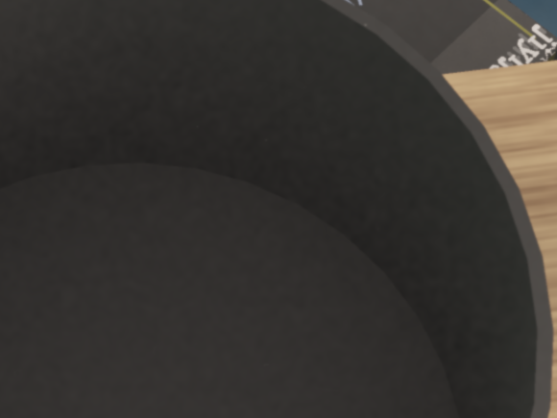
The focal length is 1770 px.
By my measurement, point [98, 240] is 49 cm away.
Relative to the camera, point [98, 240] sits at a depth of 49 cm.
